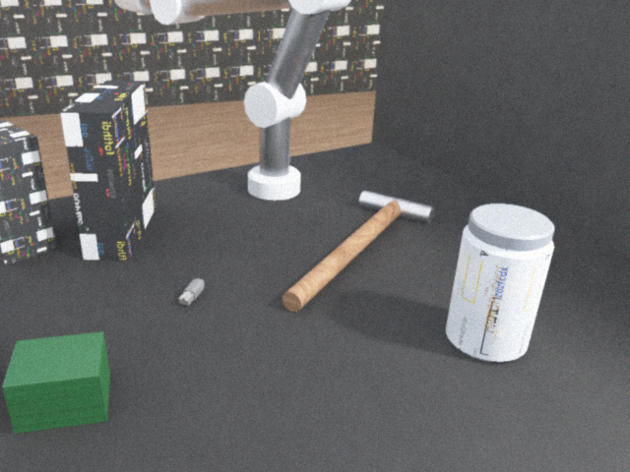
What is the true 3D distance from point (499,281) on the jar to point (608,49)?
Roughly 0.418 m.
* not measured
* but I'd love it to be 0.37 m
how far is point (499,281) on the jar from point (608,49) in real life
Roughly 0.418 m.
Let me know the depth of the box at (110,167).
Roughly 0.684 m.
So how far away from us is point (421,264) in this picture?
Roughly 0.772 m.
